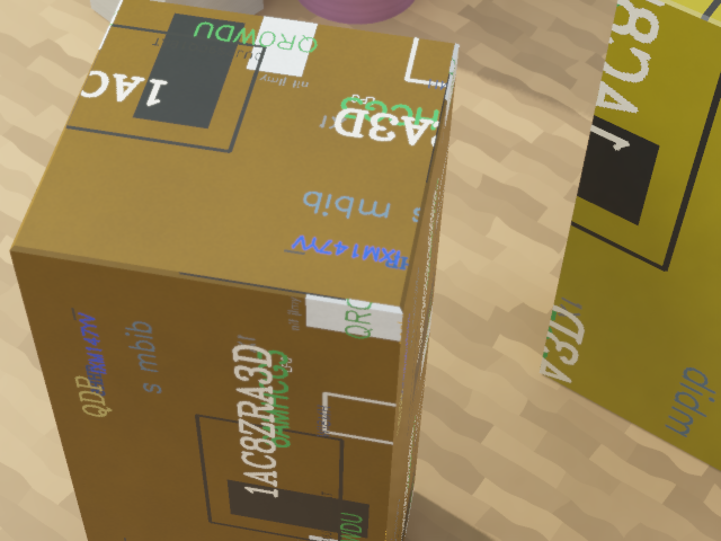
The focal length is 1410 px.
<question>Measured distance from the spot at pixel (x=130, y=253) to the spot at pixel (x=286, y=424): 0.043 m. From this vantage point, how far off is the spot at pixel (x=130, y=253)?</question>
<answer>Approximately 0.21 m</answer>
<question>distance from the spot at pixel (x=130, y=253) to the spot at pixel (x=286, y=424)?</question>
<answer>0.043 m</answer>
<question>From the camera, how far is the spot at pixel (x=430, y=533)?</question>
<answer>Approximately 0.351 m</answer>
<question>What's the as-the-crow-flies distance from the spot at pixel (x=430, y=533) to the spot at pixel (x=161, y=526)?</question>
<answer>Approximately 0.099 m</answer>
